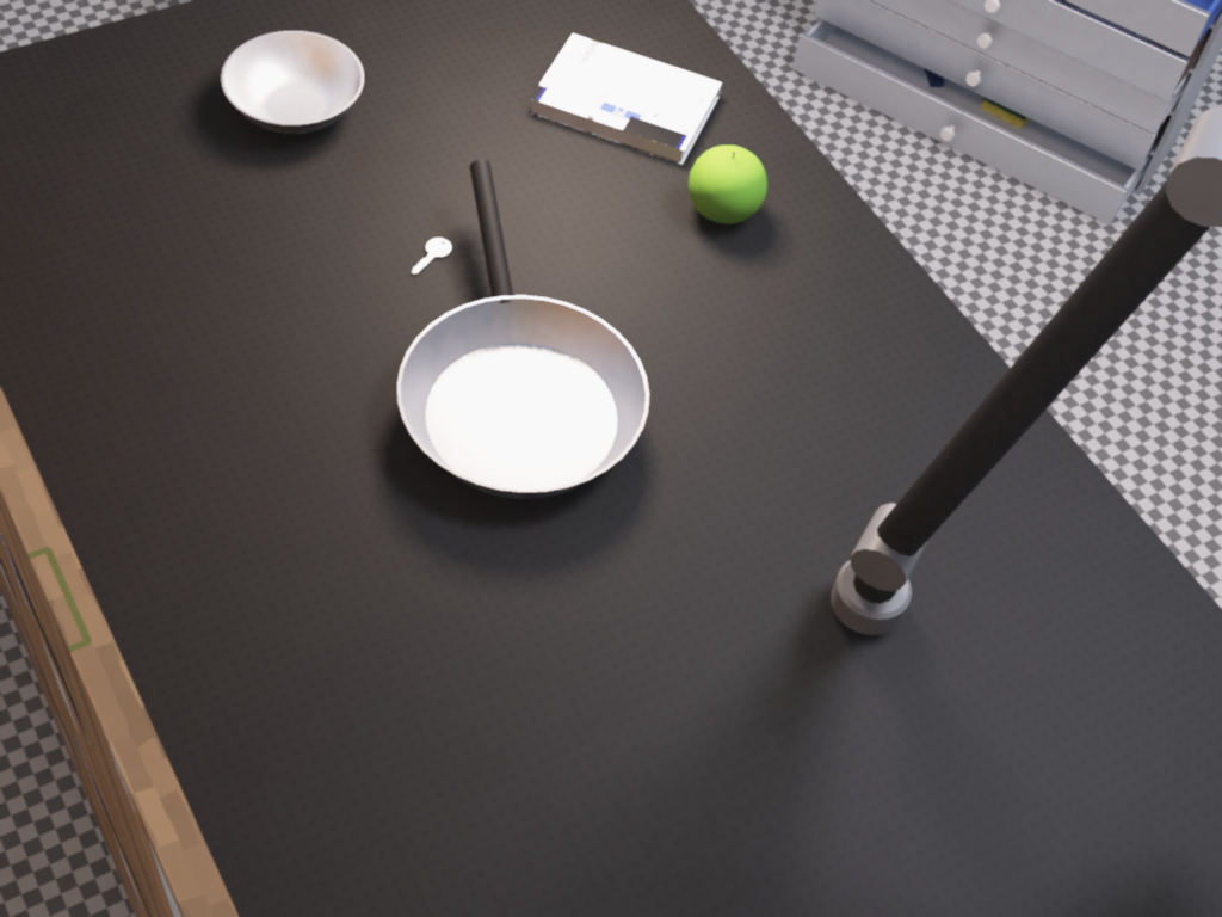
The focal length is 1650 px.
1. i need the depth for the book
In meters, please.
Around 1.87 m
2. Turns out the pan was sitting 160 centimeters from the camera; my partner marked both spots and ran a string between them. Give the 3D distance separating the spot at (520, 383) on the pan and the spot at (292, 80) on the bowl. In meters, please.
Around 0.49 m
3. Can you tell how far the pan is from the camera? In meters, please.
1.6 m
